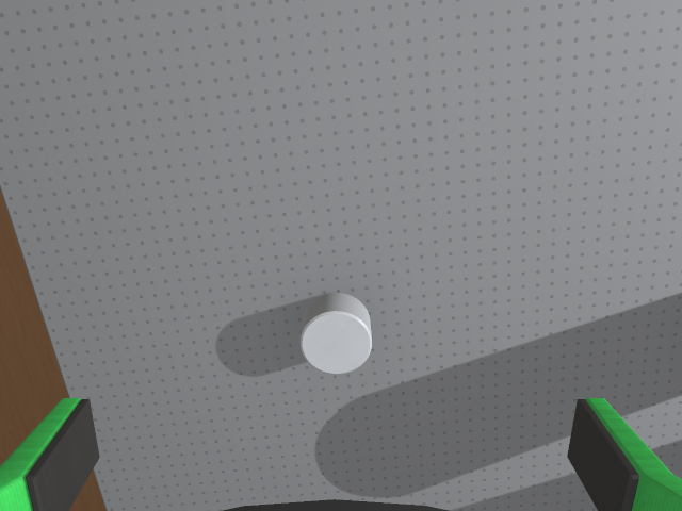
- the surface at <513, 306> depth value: 0.328m.
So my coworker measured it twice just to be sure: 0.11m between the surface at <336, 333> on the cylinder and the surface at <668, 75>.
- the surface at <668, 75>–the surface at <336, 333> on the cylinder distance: 0.11m.
